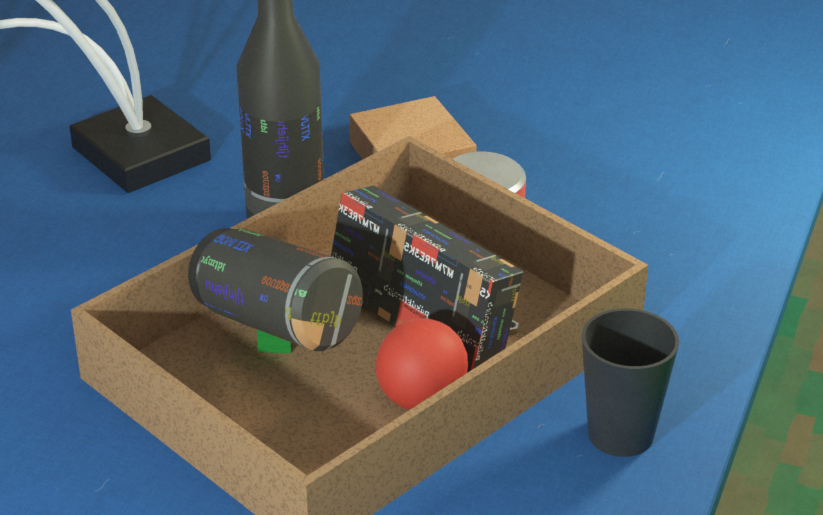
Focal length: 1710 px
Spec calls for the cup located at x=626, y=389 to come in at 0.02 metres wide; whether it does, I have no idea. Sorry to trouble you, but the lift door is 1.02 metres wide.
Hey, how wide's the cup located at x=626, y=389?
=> Roughly 0.07 metres.
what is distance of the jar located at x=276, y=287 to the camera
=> It's roughly 1.41 metres from the lens.
